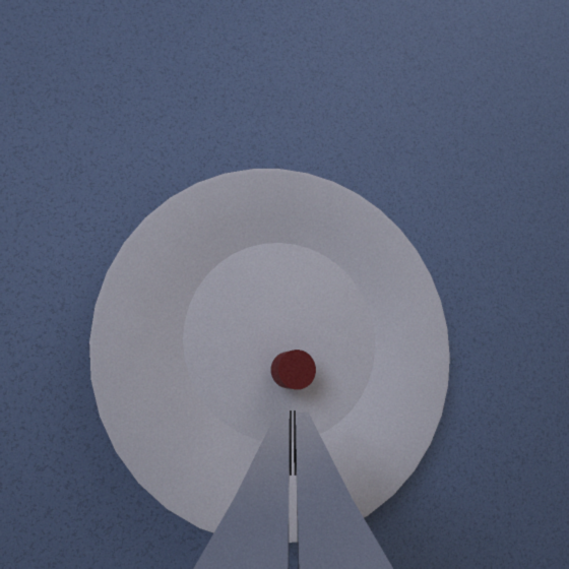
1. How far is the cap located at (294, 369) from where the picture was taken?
about 22.7 cm
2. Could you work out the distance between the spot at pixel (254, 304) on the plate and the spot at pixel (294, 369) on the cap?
about 5.4 cm
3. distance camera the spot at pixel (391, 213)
about 30.6 cm
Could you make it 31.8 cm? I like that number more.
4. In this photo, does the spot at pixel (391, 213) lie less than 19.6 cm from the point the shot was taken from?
nope
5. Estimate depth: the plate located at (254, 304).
about 25.3 cm
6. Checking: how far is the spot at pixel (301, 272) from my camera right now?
about 26.8 cm
